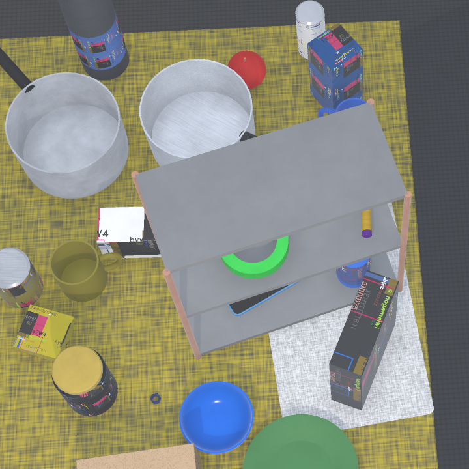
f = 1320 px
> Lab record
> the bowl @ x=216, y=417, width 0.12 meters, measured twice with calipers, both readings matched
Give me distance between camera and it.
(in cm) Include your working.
Real size = 12.0 cm (from the question)
Endpoints: (179, 417), (253, 417)
Apparent size = 253 - 179 = 74 px
Distance = focal length · real size / apparent size = 1320 · 12.0 / 74 = 214.1 cm
